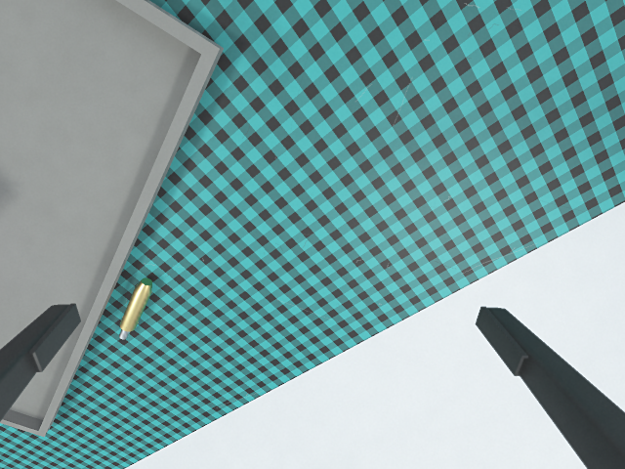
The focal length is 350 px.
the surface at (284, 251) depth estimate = 194 mm.
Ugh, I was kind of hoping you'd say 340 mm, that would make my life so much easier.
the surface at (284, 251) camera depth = 194 mm.
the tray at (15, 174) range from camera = 157 mm.
